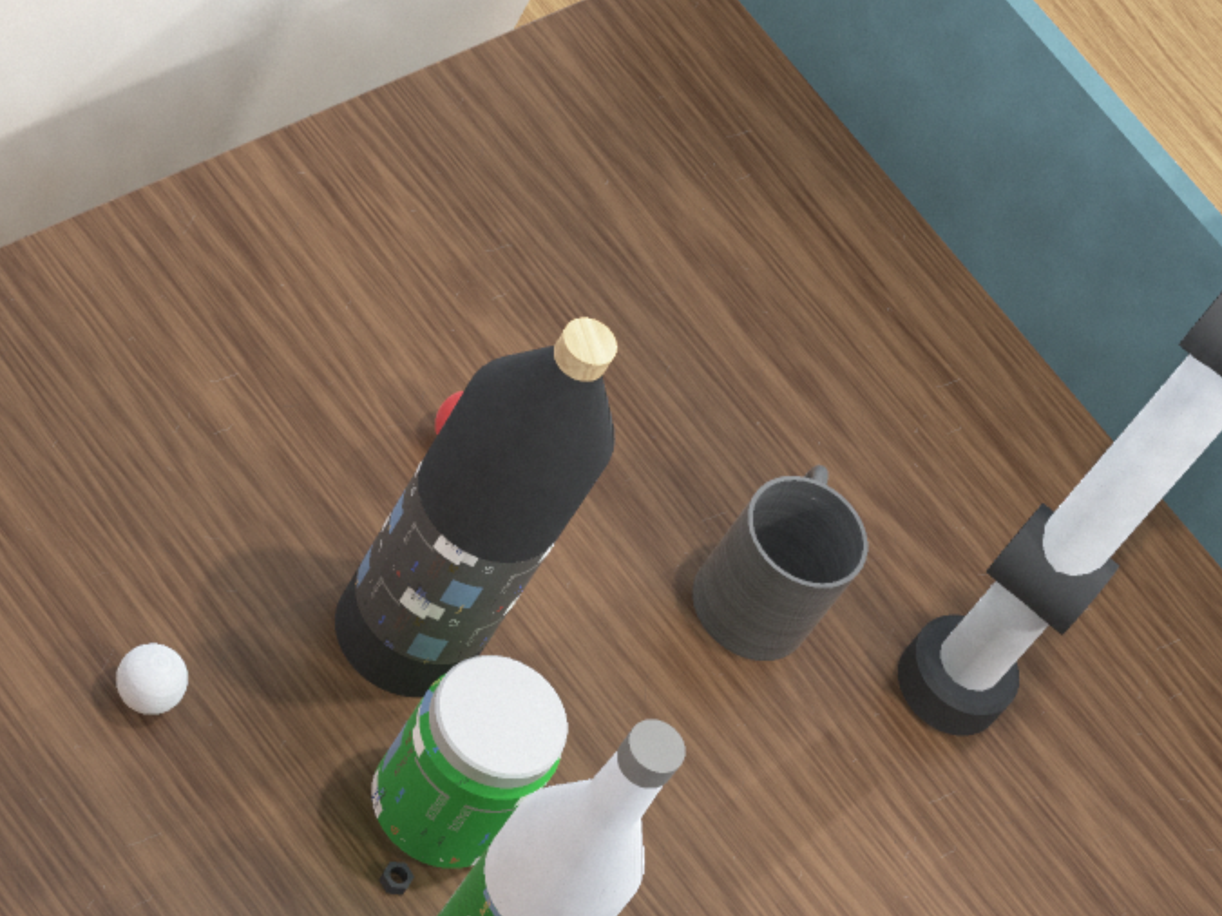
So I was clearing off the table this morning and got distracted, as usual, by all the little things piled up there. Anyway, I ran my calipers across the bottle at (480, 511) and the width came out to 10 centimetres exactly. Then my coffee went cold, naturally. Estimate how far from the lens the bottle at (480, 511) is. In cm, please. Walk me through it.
Physical span = 10.0 cm (given)
Edges: (421, 460), (551, 546)
Span in the image = √((551 − 421)² + (546 − 460)²) = 156 px
Focal length ≈ 3590 px
Depth = focal length × physical span / span in the image = 3590 × 10.0 / 156 = 230.1 cm
